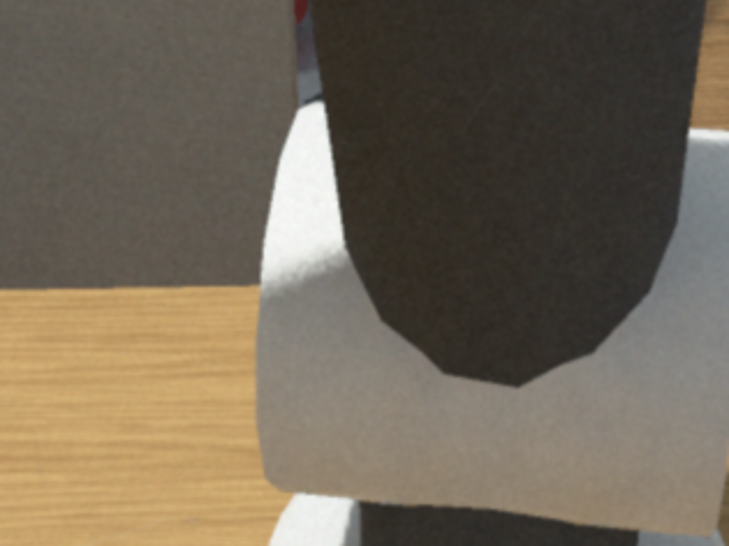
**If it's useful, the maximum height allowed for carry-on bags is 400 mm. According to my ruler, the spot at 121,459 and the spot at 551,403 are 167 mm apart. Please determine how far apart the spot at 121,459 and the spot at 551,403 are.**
The Euclidean distance from the spot at 121,459 to the spot at 551,403 measures 167 mm.

